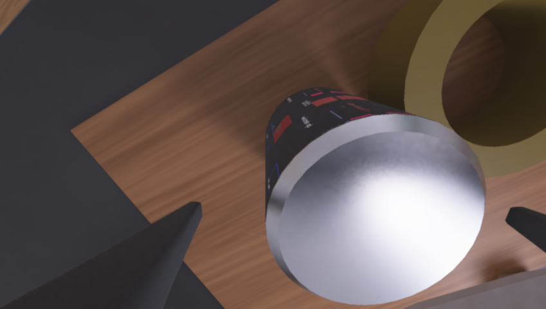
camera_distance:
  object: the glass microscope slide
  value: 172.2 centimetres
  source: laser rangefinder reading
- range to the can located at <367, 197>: 7.3 centimetres
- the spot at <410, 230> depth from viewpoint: 7.8 centimetres
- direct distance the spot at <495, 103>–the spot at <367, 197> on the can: 16.6 centimetres
